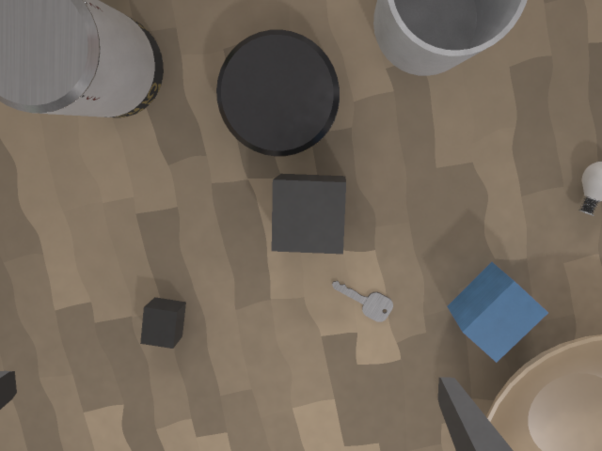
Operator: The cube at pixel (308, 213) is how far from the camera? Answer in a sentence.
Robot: It's roughly 345mm from the lens.
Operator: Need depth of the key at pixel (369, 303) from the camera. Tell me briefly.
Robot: About 402mm from the camera.
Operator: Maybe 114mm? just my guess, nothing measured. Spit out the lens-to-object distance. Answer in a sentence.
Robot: The key at pixel (369, 303) sits about 402mm away.
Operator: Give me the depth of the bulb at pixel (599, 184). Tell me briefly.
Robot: About 351mm from the camera.
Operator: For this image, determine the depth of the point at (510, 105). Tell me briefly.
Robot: Around 369mm.
